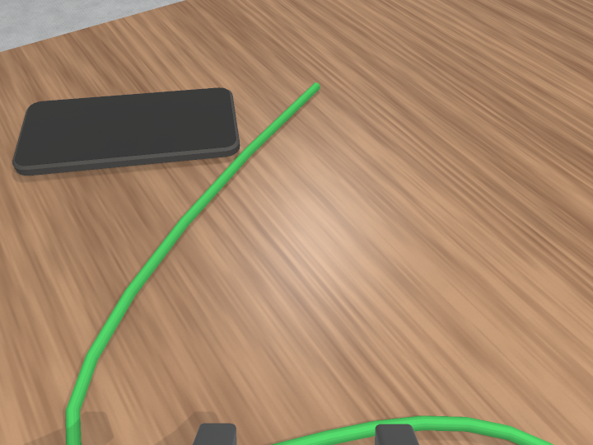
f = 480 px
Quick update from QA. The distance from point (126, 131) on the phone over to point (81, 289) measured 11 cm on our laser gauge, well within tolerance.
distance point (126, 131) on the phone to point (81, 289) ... 11 cm
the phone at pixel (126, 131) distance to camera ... 30 cm
